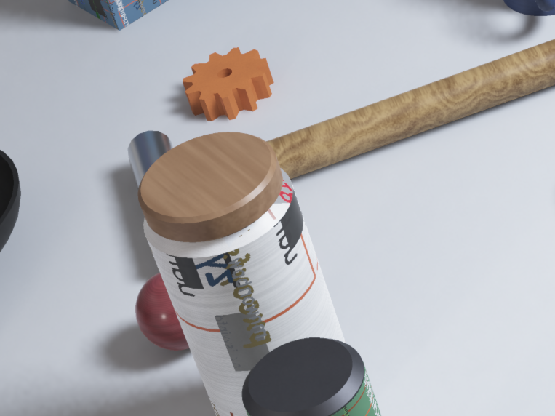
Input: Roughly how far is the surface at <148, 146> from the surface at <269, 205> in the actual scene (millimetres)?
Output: 287
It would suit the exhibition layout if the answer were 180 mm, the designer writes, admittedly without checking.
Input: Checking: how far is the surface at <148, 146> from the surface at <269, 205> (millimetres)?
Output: 287
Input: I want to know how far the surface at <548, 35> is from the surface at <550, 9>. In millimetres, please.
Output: 22
